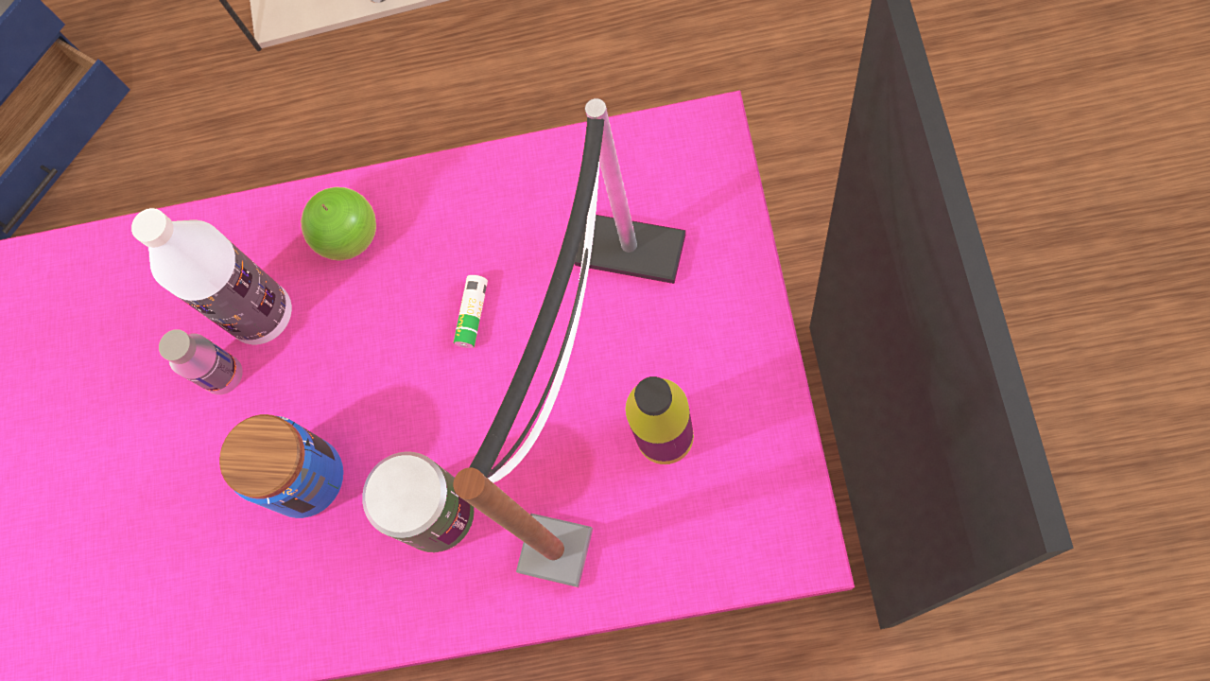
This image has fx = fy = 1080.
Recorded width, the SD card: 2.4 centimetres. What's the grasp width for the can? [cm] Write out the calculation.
Depth ≈ 91.9 cm
Opposite edges: (400, 540), (438, 464)
Size in pixels = √((438 - 400)² + (540 - 464)²) = 85 px
Actual size = depth × size in pixels / focal length = 91.9 × 85 / 1080 = 7.2 cm
